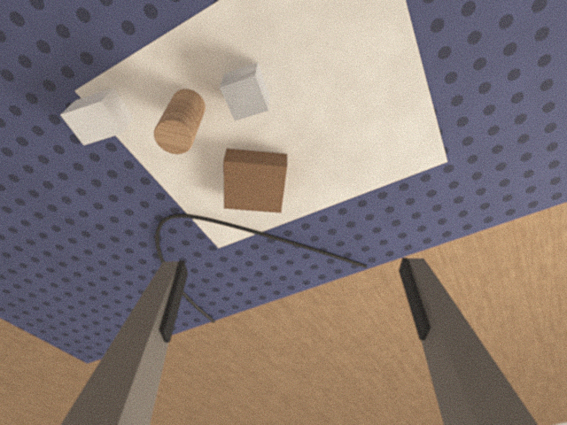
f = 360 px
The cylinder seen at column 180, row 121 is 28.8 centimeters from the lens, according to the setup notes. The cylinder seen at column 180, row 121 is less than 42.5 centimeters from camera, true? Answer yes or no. Yes
